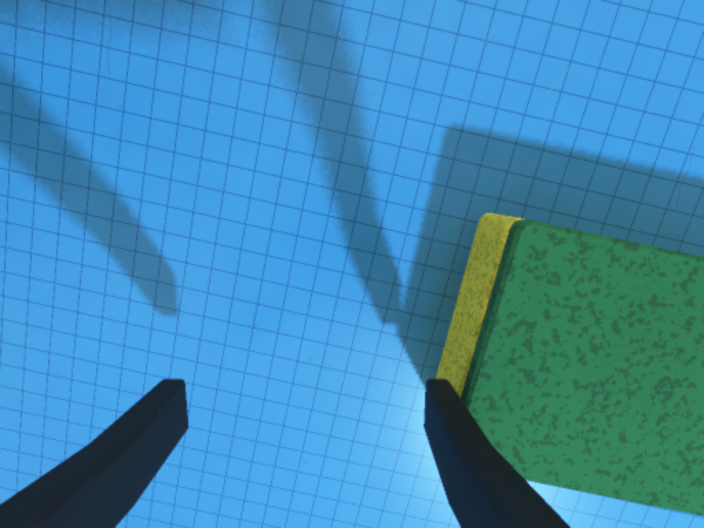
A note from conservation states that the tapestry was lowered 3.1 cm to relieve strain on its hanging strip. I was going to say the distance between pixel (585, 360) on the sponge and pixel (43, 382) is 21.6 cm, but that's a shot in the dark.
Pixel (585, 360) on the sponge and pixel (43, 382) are 17.8 cm apart.
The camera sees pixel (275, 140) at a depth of 12 cm.
